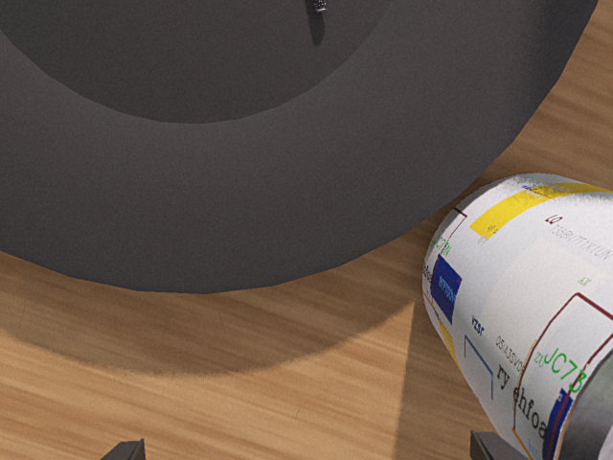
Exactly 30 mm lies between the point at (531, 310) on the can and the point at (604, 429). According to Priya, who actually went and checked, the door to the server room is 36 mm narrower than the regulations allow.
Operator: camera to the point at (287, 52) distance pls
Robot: 169 mm
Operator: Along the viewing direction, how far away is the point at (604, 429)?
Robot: 84 mm
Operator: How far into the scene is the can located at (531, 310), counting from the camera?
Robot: 110 mm
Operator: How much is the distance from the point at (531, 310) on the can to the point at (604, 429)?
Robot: 30 mm
